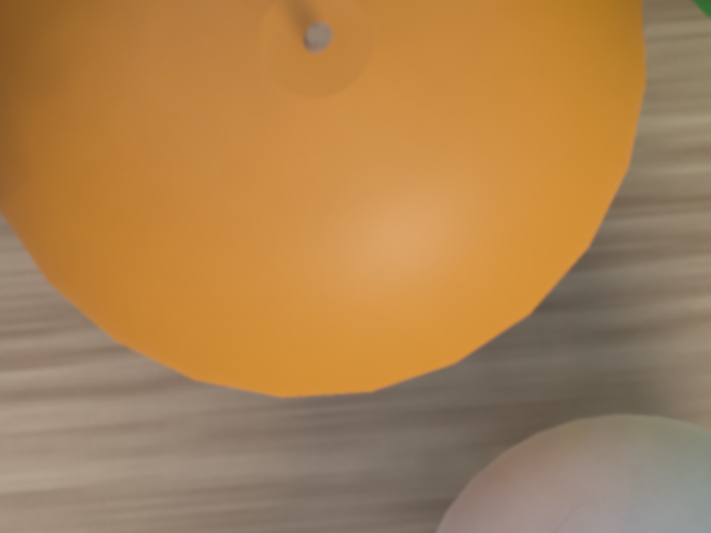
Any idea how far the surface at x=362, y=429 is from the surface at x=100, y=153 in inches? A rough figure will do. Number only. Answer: 3
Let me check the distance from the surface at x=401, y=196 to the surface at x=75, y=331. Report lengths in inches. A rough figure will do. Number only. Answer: 3
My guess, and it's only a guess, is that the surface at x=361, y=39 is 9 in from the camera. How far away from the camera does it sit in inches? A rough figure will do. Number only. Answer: 8
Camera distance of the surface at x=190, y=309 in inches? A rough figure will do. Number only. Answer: 9
